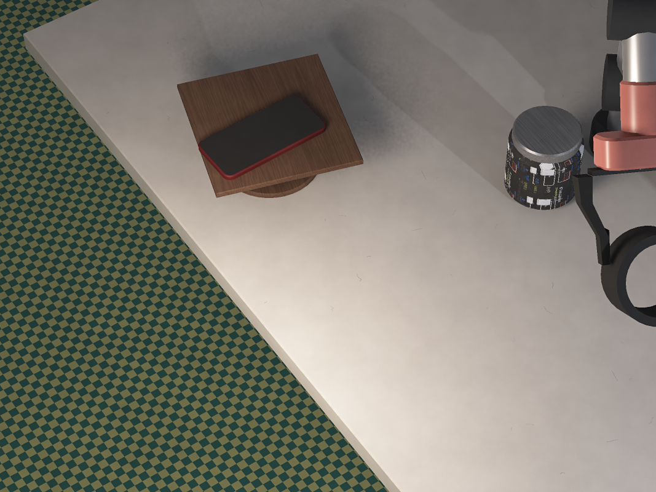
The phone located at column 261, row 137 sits 223 cm from the camera.
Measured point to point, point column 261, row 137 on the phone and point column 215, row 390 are 95 cm apart.
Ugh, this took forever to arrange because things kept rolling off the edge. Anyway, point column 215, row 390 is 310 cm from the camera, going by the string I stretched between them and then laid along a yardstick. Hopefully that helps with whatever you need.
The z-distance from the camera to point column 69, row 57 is 243 cm.
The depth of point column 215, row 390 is 310 cm.
